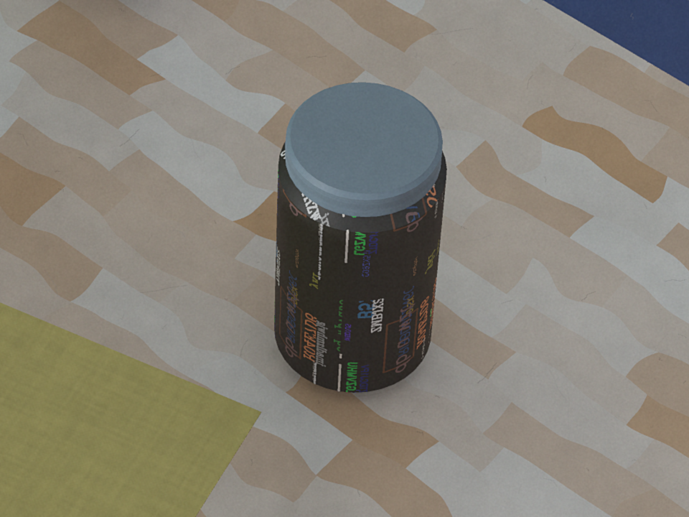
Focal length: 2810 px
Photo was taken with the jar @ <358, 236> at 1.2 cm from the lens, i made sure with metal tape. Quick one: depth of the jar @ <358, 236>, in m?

1.2 cm can't be right. It looks like about 1.2m.

